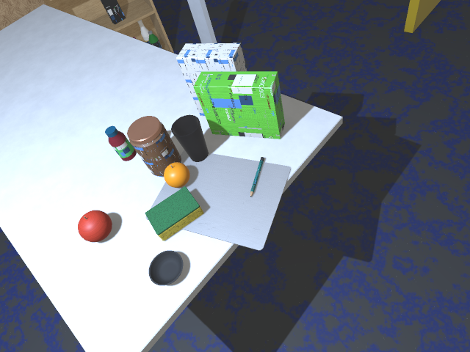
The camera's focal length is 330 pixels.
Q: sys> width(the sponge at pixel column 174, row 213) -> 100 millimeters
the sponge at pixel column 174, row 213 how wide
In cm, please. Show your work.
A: Actual span ≈ 10.0 cm, as given
Answer: 10.0 cm
